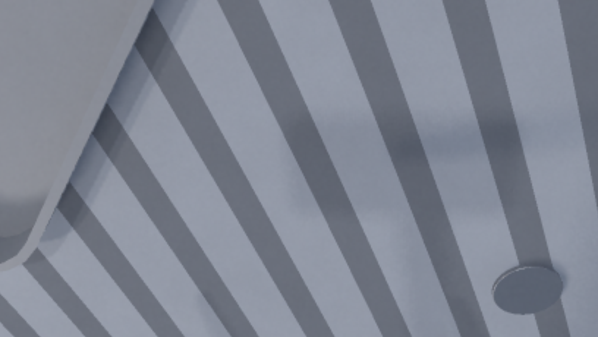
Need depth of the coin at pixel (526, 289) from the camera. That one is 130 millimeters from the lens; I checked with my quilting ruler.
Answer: 130 millimeters.
